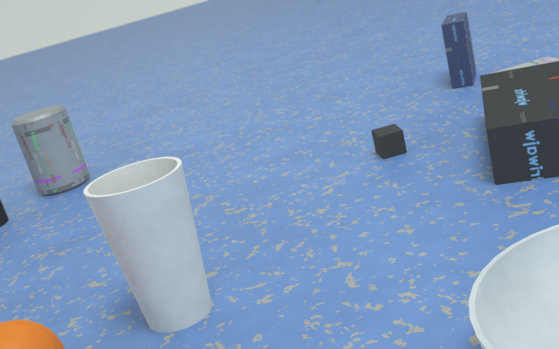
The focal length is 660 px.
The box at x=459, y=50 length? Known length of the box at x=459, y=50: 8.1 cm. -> The true length of the box at x=459, y=50, not its pixel size, is 8.1 cm.
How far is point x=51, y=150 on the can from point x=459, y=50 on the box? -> The vector from point x=51, y=150 on the can to point x=459, y=50 on the box has a length of 45.3 cm.
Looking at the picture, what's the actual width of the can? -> The span of the can from edge to edge is 5.9 cm.
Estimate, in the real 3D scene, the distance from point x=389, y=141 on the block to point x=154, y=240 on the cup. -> Straight-line distance, point x=389, y=141 on the block to point x=154, y=240 on the cup: 27 cm.
